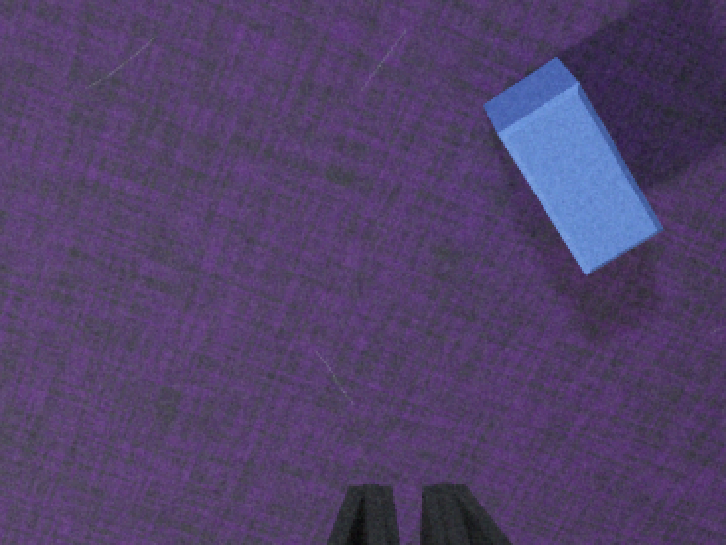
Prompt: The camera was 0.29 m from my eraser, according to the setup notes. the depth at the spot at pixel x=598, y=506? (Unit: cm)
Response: 27.5 centimeters.

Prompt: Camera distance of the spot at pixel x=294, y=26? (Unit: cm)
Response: 22.4 centimeters.

